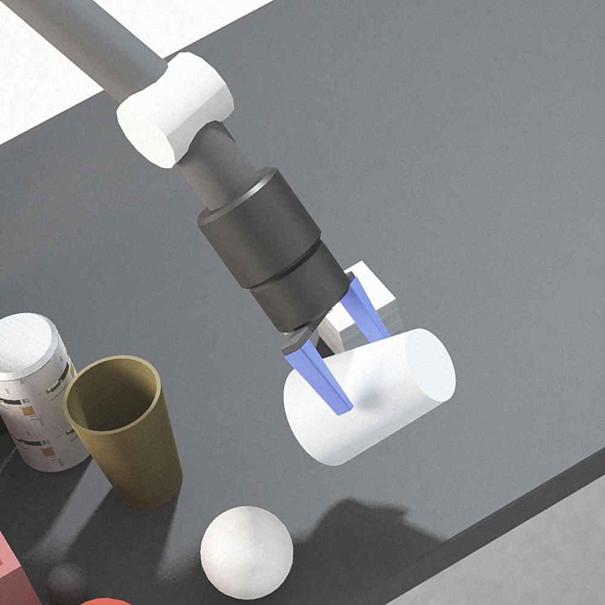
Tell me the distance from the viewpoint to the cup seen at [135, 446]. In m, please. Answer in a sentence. Along the camera's viewing axis, the cup seen at [135, 446] is 1.62 m out.
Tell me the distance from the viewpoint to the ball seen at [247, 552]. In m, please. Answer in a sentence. Relative to the camera, the ball seen at [247, 552] sits at a depth of 1.57 m.
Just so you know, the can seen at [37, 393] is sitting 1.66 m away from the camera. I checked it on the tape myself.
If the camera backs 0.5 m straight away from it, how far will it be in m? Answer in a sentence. That would be 2.16 m.
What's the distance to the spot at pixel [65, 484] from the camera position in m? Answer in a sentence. Relative to the camera, the spot at pixel [65, 484] sits at a depth of 1.72 m.
